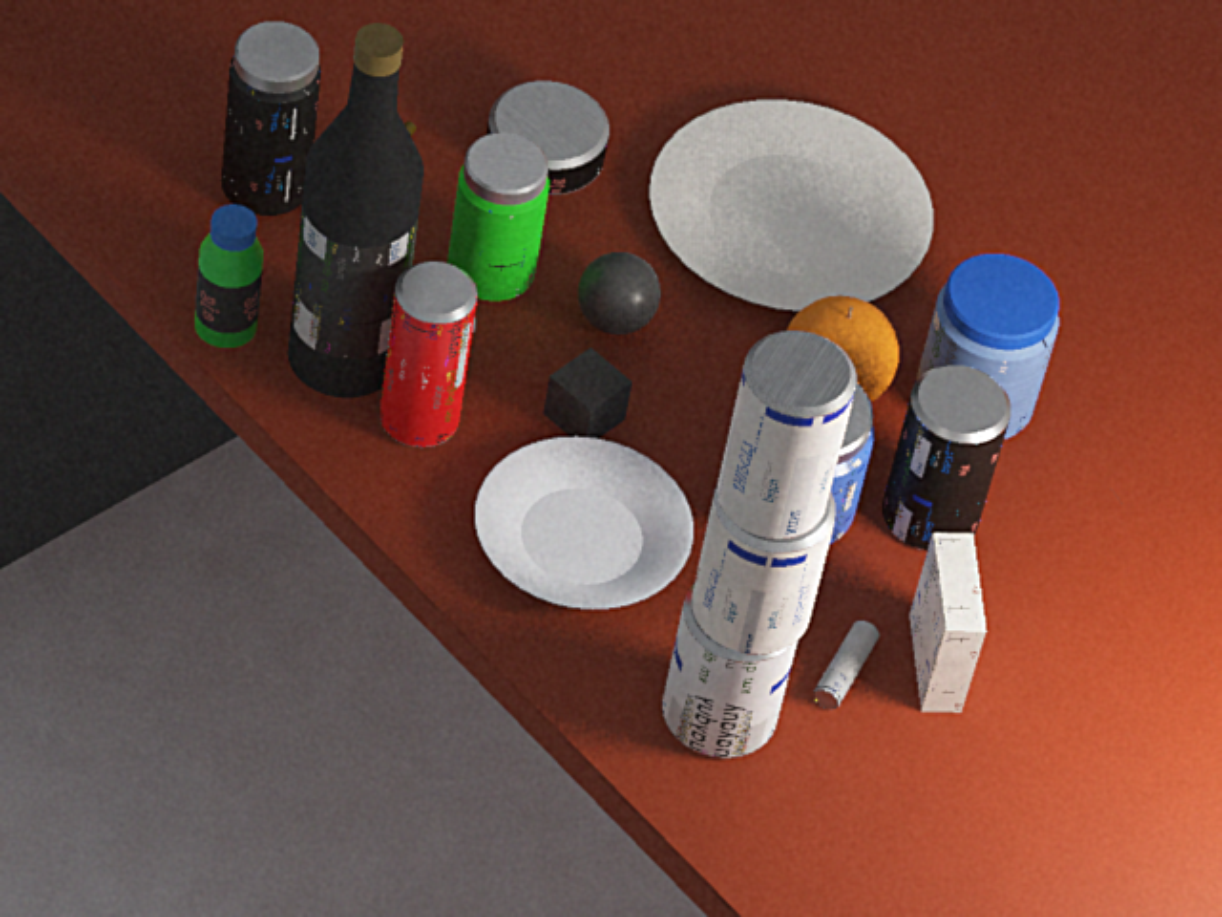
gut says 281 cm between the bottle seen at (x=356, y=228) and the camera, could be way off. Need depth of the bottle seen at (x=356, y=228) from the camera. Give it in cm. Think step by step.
Real size ≈ 7.5 cm
Endpoints: (302, 204), (418, 216)
Size in pixels = √((418 - 302)² + (216 - 204)²) = 117 px
Focal length ≈ 4420 px
Distance from the camera = focal length × real size / size in pixels = 4420 × 7.5 / 117 = 283.3 cm
